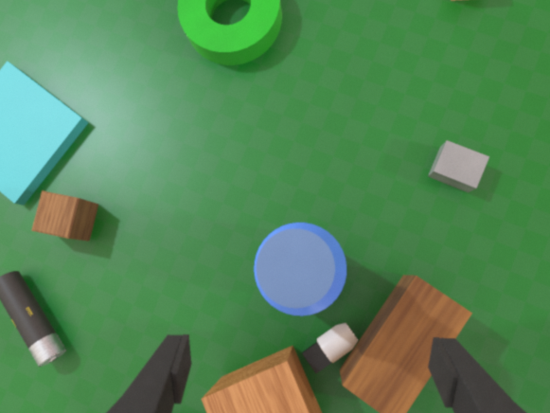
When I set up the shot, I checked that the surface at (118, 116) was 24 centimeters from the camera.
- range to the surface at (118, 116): 24 centimeters.
